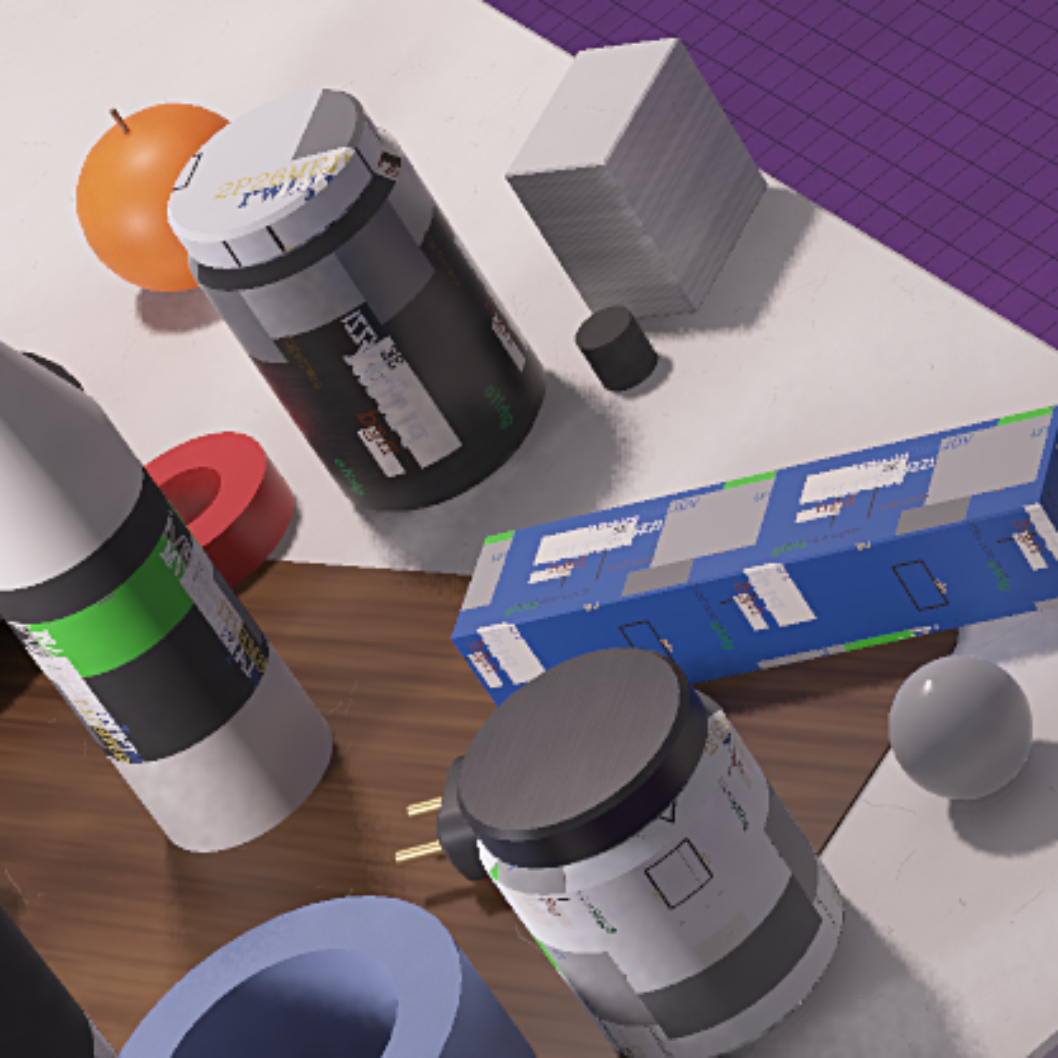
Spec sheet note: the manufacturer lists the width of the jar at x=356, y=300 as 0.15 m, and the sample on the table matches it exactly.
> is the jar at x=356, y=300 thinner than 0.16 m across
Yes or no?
yes
